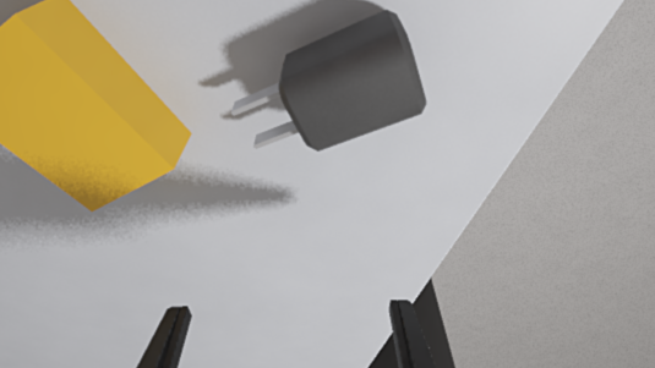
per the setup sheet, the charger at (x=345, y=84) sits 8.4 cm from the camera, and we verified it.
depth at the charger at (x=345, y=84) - 8.4 cm
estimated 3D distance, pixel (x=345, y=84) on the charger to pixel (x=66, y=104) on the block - 7 cm
